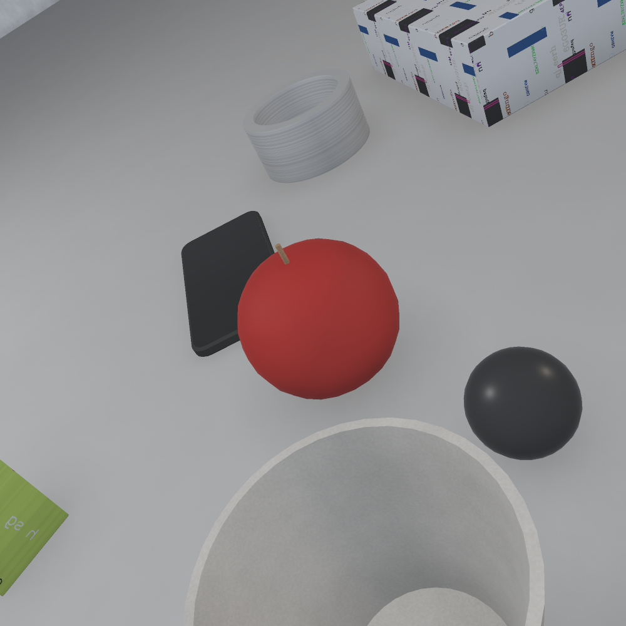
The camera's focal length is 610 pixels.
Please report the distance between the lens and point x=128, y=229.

0.571 m

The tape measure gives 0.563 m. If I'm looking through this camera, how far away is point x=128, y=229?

0.563 m

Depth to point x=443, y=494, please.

0.178 m

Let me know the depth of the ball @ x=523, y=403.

0.21 m

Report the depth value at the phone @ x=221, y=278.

0.413 m

